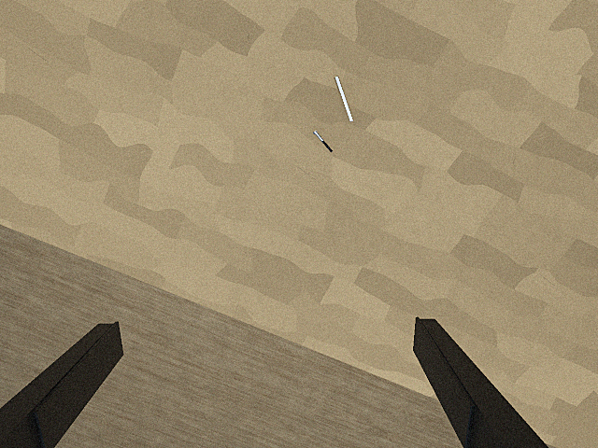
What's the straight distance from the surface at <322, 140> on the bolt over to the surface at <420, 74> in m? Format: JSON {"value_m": 0.113}
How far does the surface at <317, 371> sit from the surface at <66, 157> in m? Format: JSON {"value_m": 1.29}
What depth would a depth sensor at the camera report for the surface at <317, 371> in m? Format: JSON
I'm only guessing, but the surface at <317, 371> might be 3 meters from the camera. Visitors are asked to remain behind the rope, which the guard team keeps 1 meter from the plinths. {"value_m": 1.452}
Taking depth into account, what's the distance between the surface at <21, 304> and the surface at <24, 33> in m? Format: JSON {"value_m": 1.428}
